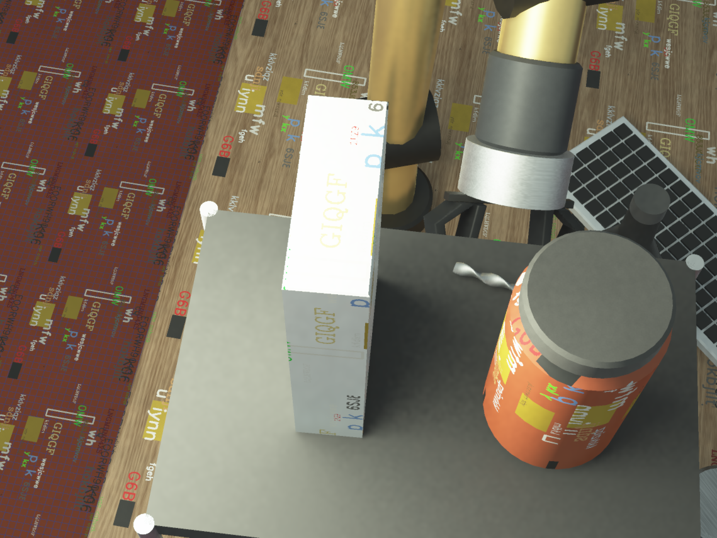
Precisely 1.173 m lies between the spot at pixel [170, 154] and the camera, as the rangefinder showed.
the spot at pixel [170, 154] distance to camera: 1.173 m
